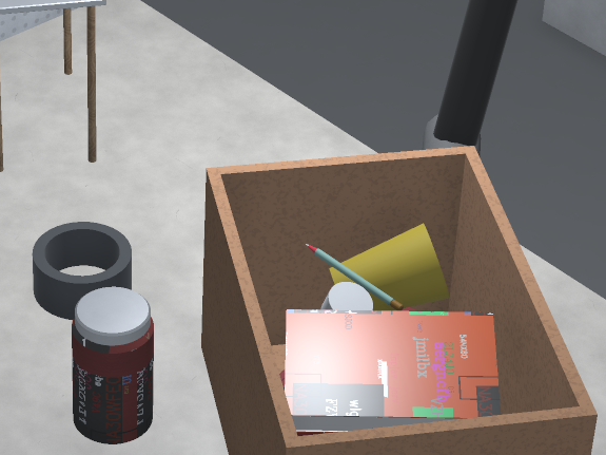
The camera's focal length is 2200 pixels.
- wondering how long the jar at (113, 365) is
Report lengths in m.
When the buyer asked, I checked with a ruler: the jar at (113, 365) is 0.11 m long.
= 0.11
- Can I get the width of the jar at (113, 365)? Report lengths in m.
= 0.05
